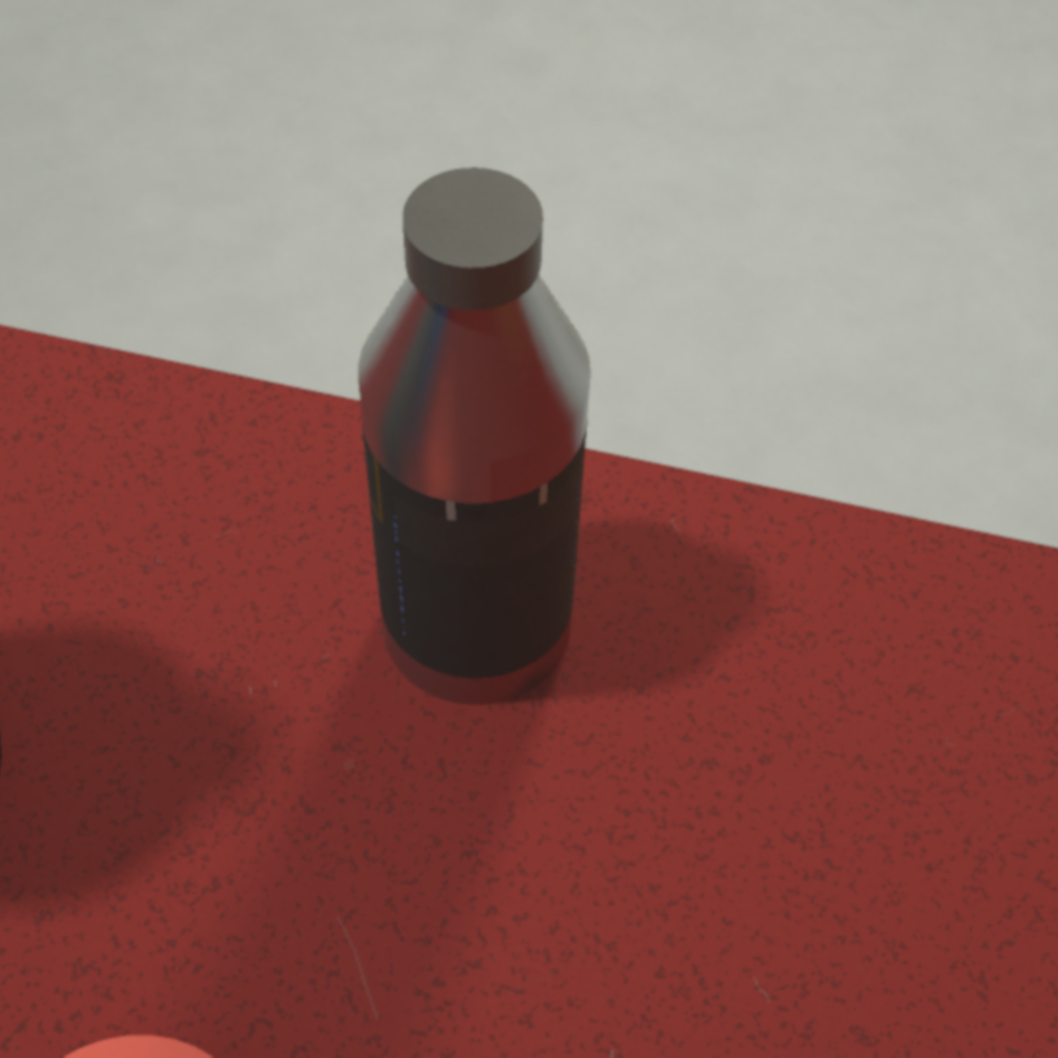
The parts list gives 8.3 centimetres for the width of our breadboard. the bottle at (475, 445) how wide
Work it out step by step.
Distance from the camera ≈ 39.2 cm
Endpoints: (364, 435), (586, 435)
Size in pixels = 586 - 364 = 222 px
Focal length ≈ 1660 px
Real size = distance from the camera · size in pixels / focal length = 39.2 · 222 / 1660 = 5.2 cm
